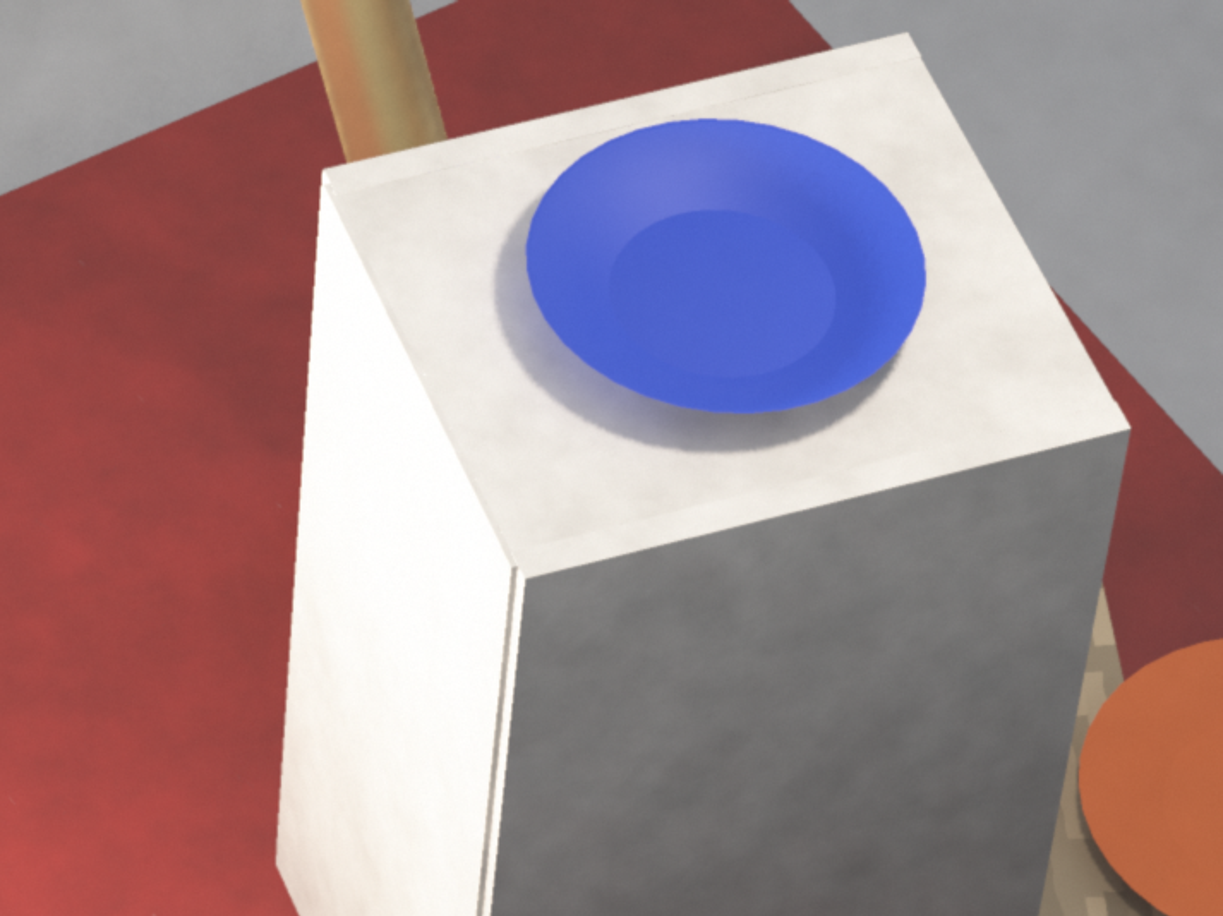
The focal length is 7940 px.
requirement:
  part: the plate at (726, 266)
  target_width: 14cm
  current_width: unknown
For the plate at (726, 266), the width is 19cm.
